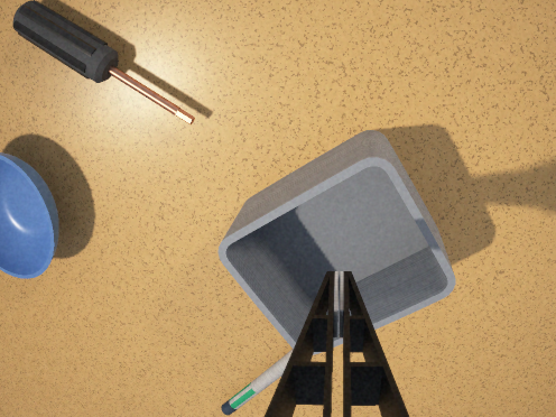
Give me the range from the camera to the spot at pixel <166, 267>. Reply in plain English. Seen from the camera, the spot at pixel <166, 267> lies at a depth of 282 mm.
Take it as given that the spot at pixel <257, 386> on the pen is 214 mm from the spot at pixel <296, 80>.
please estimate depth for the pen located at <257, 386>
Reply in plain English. In camera coordinates, the pen located at <257, 386> has a depth of 301 mm.
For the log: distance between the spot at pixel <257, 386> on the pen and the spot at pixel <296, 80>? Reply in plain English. Measured point to point, the spot at pixel <257, 386> on the pen and the spot at pixel <296, 80> are 214 mm apart.
